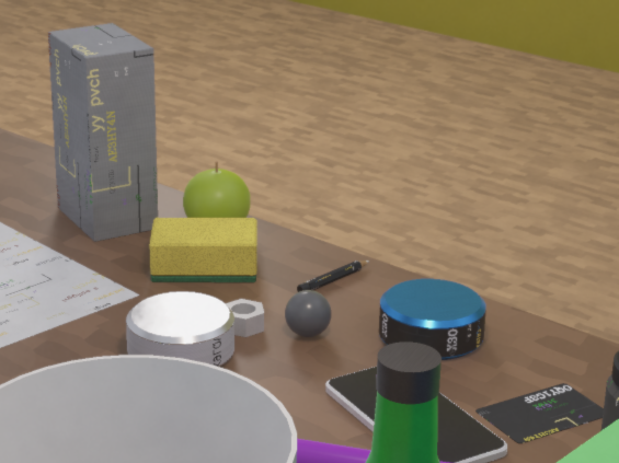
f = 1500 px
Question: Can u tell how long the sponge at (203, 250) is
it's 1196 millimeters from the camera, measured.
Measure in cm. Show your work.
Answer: Distance ≈ 119.6 cm (your figure)
Opposite edges: (150, 250), (255, 250)
Apparent span = 255 - 150 = 105 px
Real span = distance * apparent span / focal length = 119.6 * 105 / 1500 = 8.4 cm
